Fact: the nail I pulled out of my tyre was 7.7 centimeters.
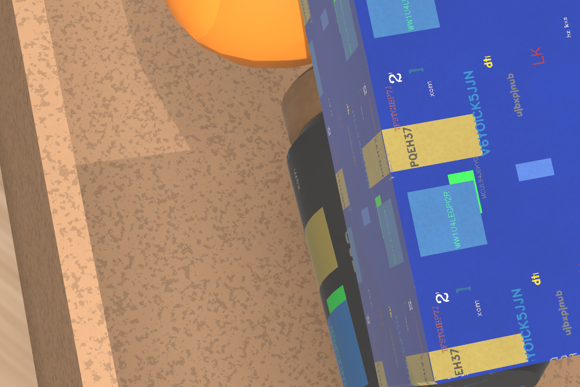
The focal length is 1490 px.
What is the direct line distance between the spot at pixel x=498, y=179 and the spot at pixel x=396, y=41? ~3.9 centimeters
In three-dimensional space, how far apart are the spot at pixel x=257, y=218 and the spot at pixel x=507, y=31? ~15.2 centimeters
